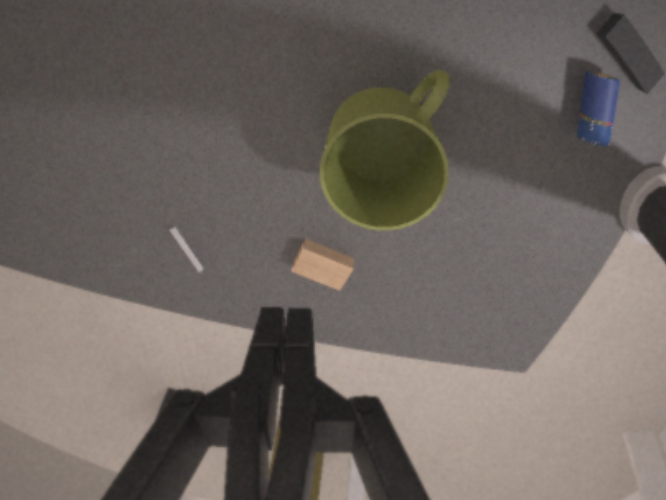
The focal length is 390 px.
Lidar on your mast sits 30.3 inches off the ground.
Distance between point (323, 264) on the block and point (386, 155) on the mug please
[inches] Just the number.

5.2

